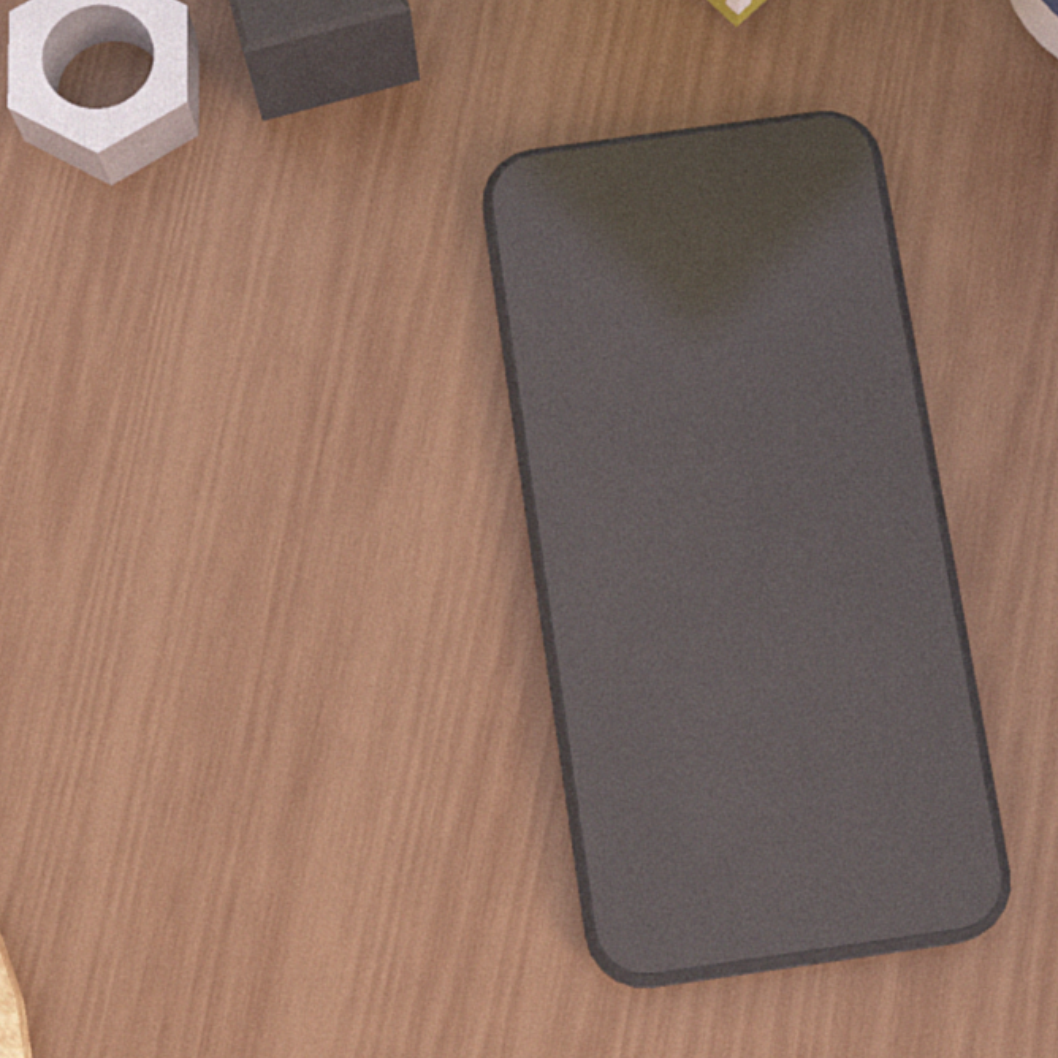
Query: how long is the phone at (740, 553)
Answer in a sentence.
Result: The overall length of the phone at (740, 553) works out to 15.2 centimeters.
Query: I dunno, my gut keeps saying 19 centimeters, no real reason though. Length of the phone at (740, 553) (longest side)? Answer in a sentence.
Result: The overall length of the phone at (740, 553) works out to 15.2 centimeters.
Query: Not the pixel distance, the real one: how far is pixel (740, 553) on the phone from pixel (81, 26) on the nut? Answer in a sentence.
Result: The Euclidean distance from pixel (740, 553) on the phone to pixel (81, 26) on the nut measures 15.5 centimeters.
